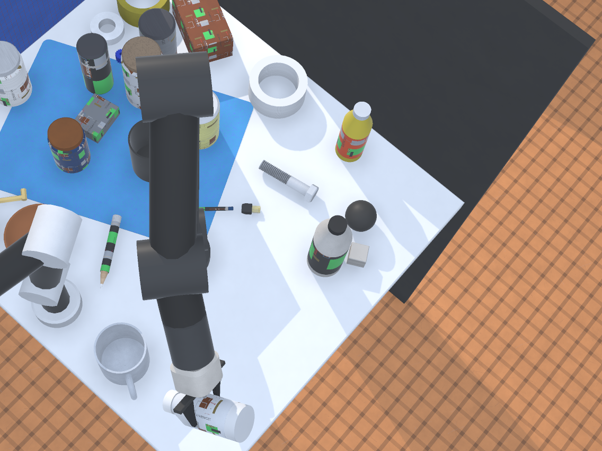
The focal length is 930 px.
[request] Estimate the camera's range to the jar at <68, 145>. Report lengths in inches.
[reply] 62.1 inches
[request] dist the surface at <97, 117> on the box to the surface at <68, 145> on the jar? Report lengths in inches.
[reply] 5 inches
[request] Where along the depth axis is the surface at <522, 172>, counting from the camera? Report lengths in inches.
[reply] 111.1 inches
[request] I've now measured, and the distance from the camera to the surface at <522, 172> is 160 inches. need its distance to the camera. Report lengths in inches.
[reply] 160 inches
